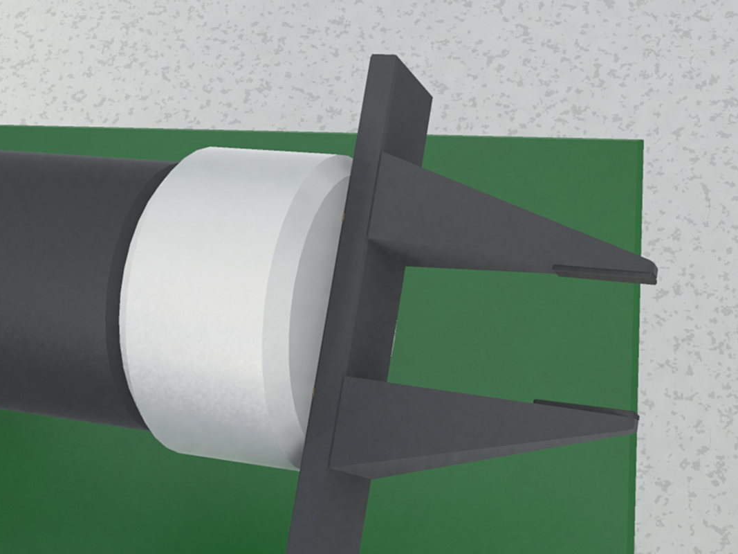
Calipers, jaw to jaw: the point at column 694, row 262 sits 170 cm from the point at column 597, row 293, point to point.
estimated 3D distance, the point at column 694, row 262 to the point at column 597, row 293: 170 cm
